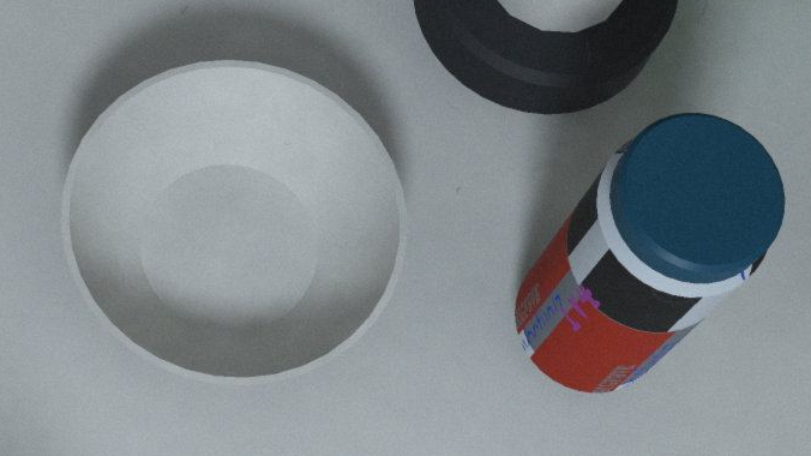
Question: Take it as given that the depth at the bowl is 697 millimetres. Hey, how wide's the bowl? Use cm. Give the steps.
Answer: Depth ≈ 69.7 cm (from the question)
Edge pixels: (61, 222), (406, 222)
Size in the image = 406 − 61 = 345 px
Focal length ≈ 1830 px
Real size = depth × size in the image / focal length = 69.7 × 345 / 1830 = 13.1 cm
